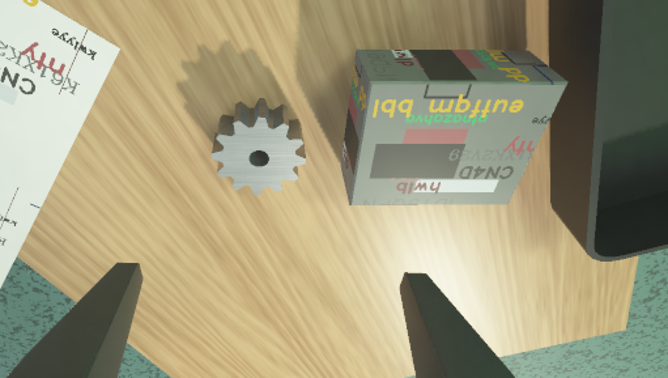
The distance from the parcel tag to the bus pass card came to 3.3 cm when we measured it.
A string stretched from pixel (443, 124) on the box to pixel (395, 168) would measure 2.7 cm.
